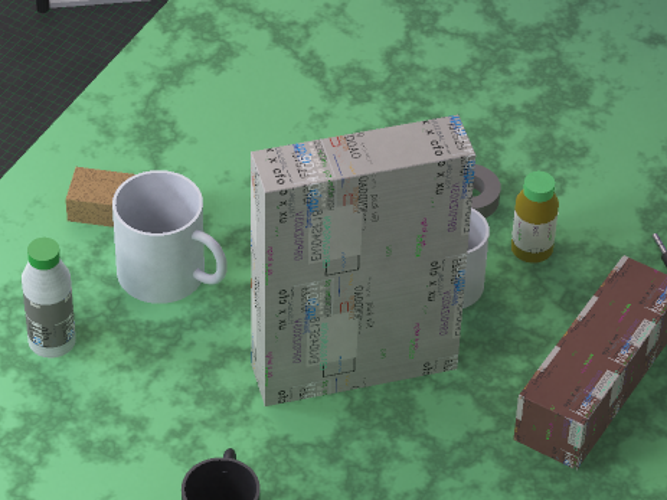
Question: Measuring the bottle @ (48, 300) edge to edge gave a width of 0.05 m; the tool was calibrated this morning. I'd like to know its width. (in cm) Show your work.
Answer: True size = 5.0 cm (from the question)
No estimate is needed, so the answer is 5.0 cm.
